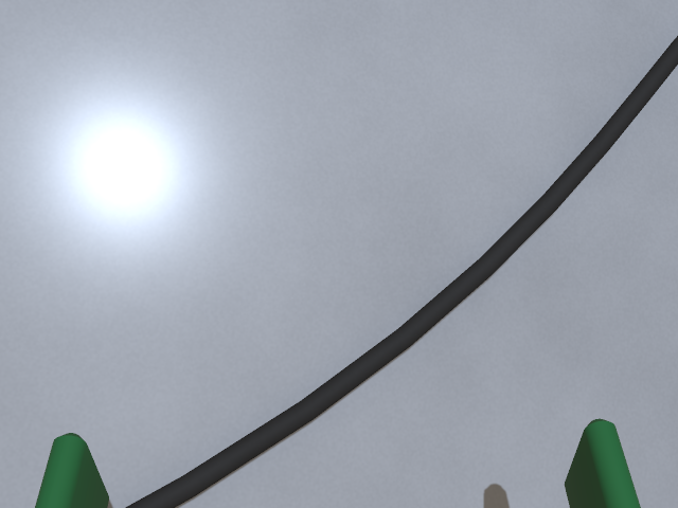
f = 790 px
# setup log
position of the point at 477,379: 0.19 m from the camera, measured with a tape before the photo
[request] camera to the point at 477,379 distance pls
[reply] 0.19 m.
